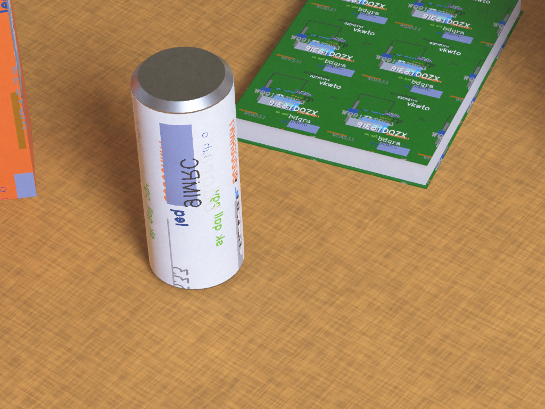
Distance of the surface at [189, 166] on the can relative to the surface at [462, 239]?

Approximately 18 cm.

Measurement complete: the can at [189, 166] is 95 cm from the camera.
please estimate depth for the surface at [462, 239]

Depth: 103 cm.

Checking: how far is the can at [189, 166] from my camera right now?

No need to estimate: it's 95 cm.

